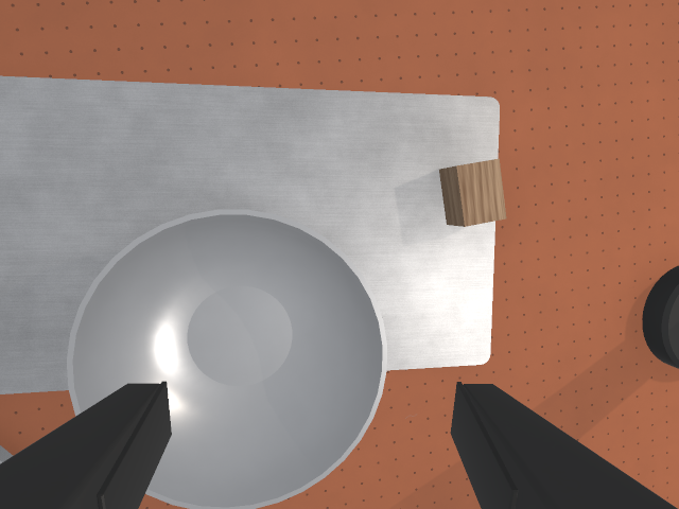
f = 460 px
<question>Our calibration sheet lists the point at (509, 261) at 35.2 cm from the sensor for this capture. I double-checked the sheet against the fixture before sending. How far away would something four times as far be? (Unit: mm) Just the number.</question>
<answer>1408</answer>
